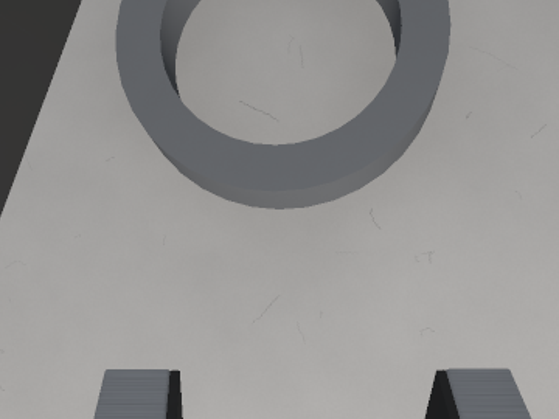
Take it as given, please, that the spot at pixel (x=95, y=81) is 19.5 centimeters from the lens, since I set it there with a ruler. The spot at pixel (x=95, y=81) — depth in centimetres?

19.5

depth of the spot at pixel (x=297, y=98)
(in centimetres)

19

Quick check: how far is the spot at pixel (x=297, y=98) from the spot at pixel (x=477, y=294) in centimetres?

6.3

